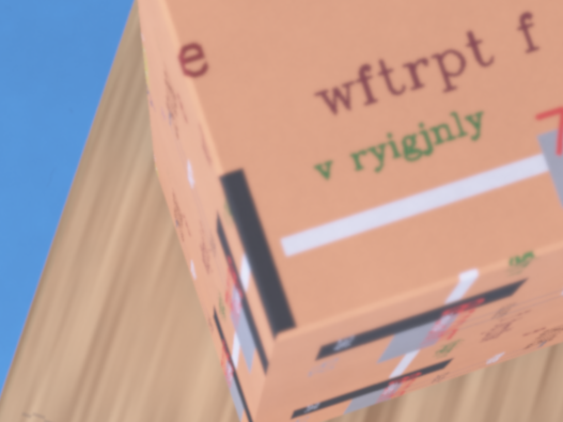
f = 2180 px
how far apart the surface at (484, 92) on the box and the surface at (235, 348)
About 102 mm
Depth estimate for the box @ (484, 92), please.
About 292 mm
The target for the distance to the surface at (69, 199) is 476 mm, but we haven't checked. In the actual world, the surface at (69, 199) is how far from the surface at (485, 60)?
About 180 mm
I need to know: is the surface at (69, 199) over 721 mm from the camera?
No
